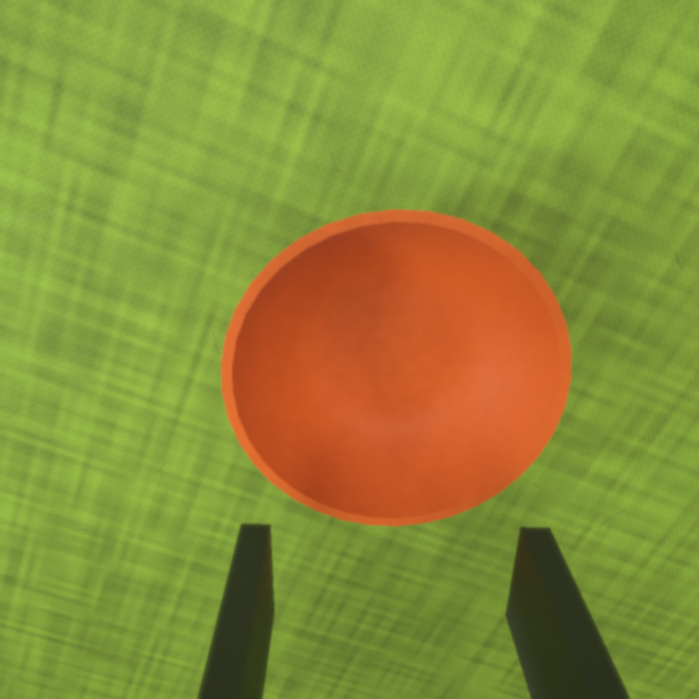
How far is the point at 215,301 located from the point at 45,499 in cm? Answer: 10.1 centimeters
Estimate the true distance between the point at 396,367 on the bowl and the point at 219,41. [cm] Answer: 10.4 centimeters
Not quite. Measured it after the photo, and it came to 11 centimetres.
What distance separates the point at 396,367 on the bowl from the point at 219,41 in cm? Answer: 11 centimeters
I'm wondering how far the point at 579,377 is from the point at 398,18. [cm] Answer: 12.7 centimeters
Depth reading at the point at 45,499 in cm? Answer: 21.9 centimeters
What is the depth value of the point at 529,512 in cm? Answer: 22.2 centimeters
